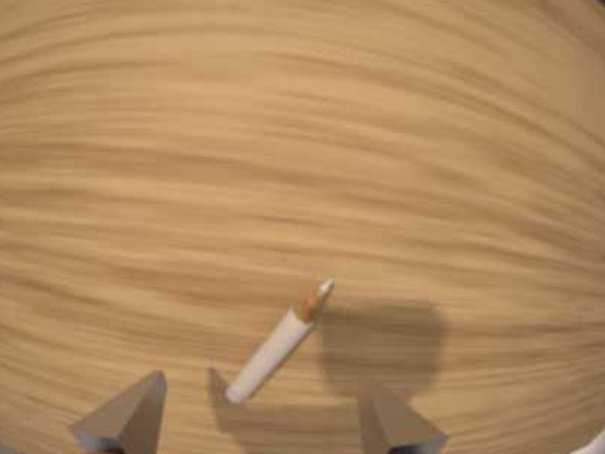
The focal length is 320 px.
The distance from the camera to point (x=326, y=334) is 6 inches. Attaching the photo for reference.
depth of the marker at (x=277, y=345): 5 inches
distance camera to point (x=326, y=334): 6 inches
